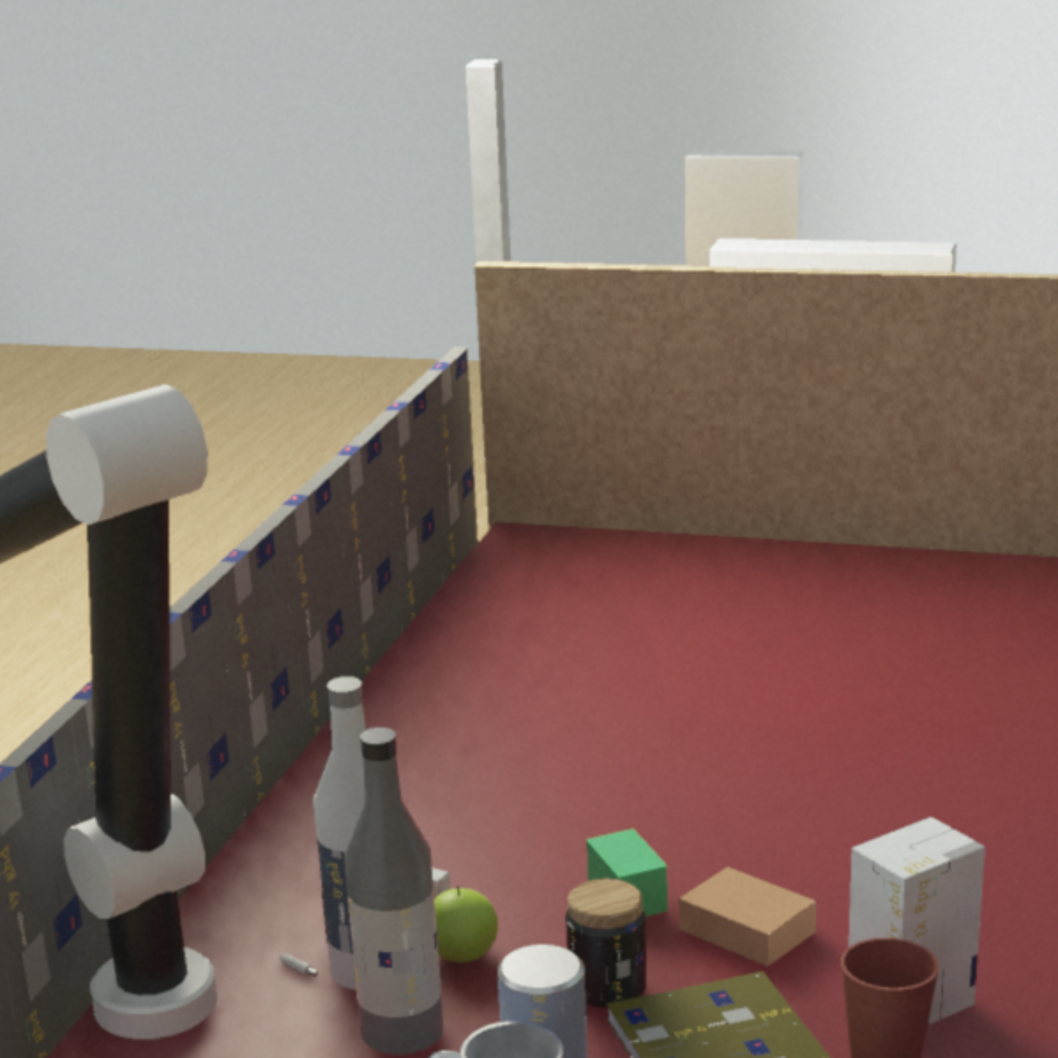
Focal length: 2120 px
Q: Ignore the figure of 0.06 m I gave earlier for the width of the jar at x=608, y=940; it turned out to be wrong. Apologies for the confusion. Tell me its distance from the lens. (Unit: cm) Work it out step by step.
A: True size ≈ 7.0 cm
Edges: (567, 944), (645, 944)
Size in the image = 645 − 567 = 78 px
Distance = focal length × true size ÷ size in the image = 2120 × 7.0 ÷ 78 = 190.3 cm
